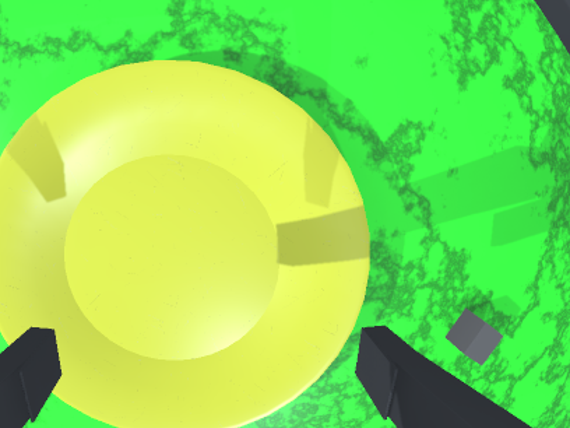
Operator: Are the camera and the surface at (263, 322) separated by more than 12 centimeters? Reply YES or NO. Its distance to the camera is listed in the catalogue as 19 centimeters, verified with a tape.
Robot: YES.
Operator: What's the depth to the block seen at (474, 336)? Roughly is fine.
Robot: Seen from the camera, the block seen at (474, 336) lies at a depth of 20 centimeters.
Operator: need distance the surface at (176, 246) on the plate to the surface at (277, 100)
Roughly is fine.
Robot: A straight line from the surface at (176, 246) on the plate to the surface at (277, 100) would be 8 centimeters long.
